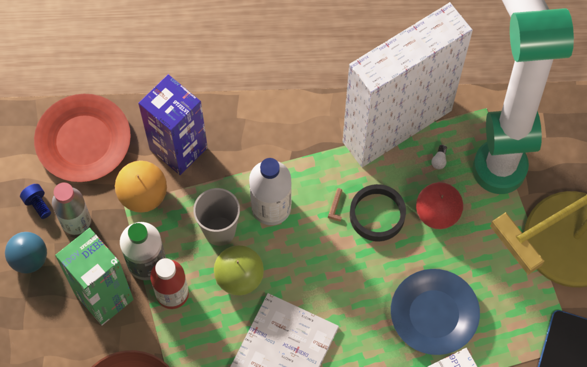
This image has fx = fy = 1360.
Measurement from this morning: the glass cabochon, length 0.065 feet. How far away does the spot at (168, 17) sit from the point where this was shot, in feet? Approx. 10.2 feet
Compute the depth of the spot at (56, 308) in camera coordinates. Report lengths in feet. Approx. 7.2 feet
